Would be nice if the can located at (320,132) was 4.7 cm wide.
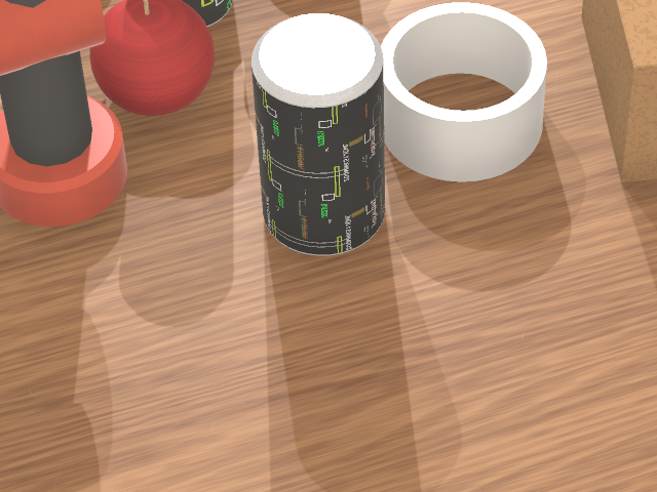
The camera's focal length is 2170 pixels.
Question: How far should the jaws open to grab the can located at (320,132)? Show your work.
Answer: Distance from the camera ≈ 110.8 cm
Opposite edges: (256, 135), (383, 133)
Apparent span = √((383 − 256)² + (135 − 133)²) = 127 px
Physical span = distance from the camera × apparent span ÷ focal length = 110.8 × 127 ÷ 2170 = 6.5 cm
